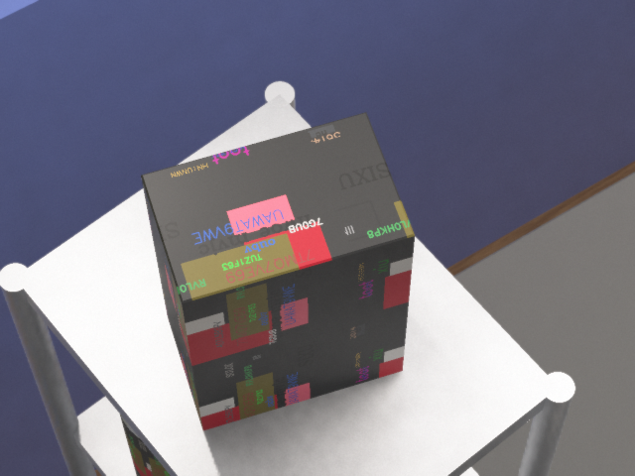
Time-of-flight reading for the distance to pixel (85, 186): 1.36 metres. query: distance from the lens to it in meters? 1.36 metres
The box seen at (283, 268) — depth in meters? approx. 0.66 metres
